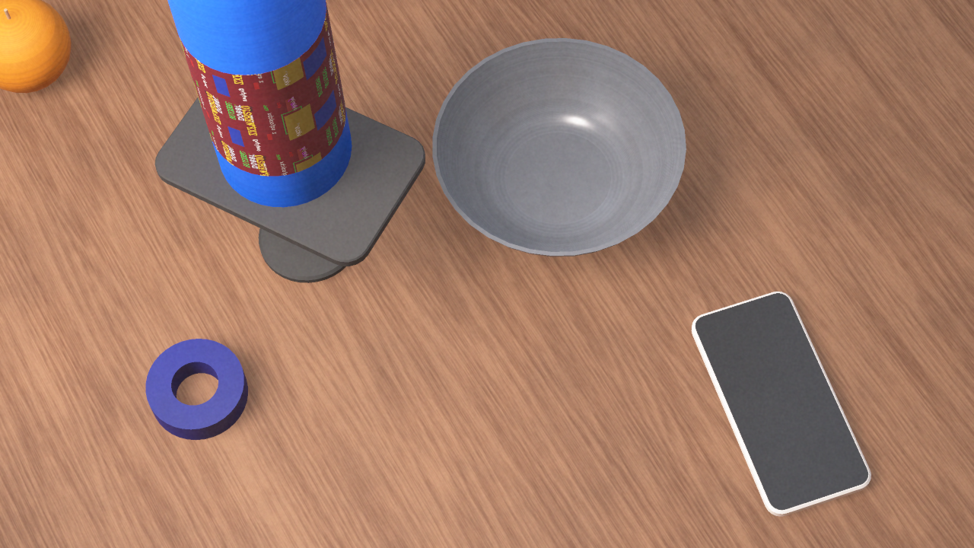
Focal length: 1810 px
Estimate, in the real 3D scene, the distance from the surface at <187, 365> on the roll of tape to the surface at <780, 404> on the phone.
~0.4 m.
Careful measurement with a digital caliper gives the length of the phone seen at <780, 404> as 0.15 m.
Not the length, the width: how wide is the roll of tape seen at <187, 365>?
~0.07 m.
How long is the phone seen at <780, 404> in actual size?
0.15 m.
